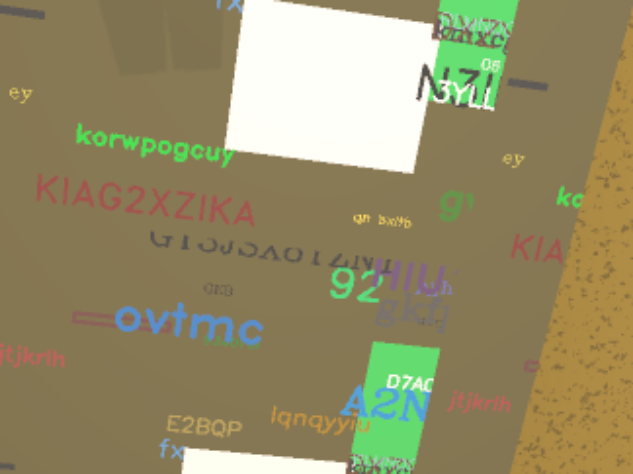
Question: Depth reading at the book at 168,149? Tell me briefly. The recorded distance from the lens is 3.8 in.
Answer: It's 3.8 in.

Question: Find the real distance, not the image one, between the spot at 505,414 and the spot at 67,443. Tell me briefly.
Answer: Straight line: 2.3 in.

